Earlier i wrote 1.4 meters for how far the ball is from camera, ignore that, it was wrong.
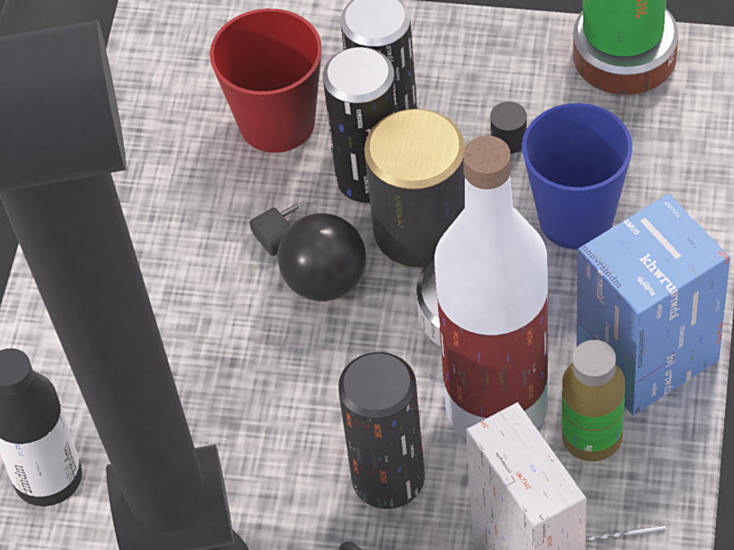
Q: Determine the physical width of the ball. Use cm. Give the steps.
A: Distance from the camera ~ 174.6 cm
Edge pixels: (284, 232), (357, 281)
Span in pixels = sqrt((357 - 284)**2 + (281 - 232)**2) = 88 px
Focal length ~ 2340 px
True span = distance from the camera * span in pixels / focal length = 174.6 * 88 / 2340 = 6.6 cm
